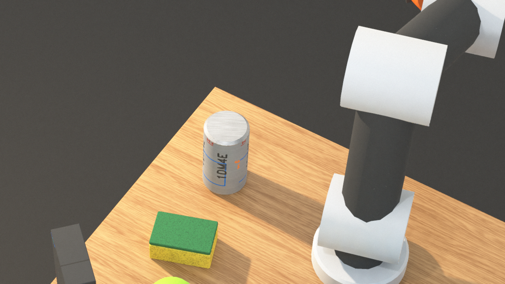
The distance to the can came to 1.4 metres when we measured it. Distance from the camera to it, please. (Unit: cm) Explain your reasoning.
Distance = 140.0 cm (as stated)
There's nothing to calculate: the depth is 140.0 cm.
